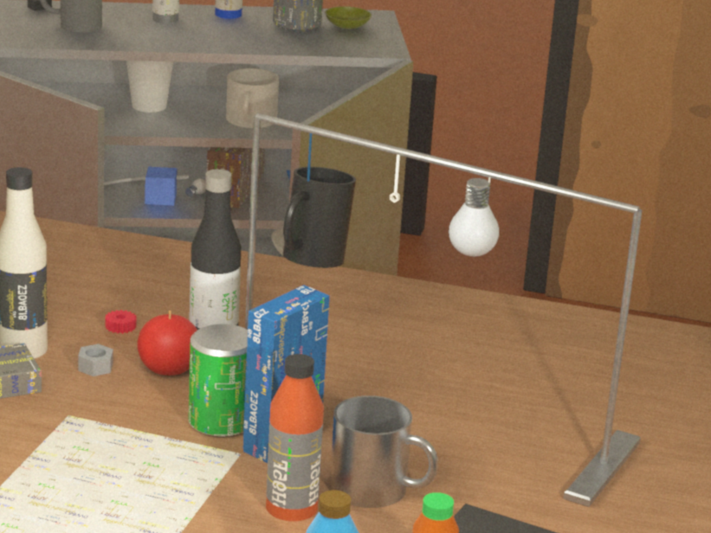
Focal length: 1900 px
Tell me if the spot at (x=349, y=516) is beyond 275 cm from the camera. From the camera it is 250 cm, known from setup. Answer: no
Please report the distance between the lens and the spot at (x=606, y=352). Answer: 332 cm
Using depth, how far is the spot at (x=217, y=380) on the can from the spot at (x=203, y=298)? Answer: 27 cm
